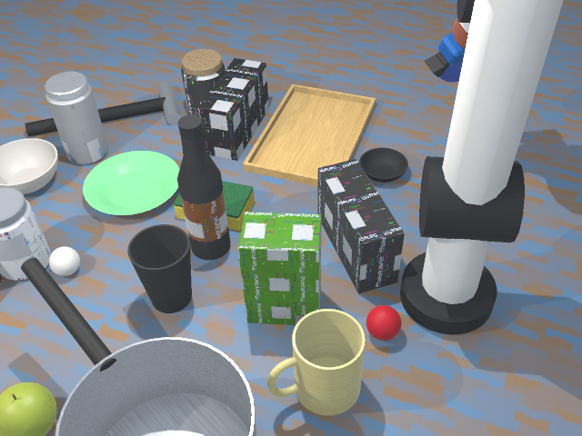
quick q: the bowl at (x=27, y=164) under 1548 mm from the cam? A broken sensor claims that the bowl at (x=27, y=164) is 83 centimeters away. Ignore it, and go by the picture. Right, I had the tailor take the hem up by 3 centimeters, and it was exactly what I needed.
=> Yes
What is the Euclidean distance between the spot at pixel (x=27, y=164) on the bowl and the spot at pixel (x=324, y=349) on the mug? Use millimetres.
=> 637 mm
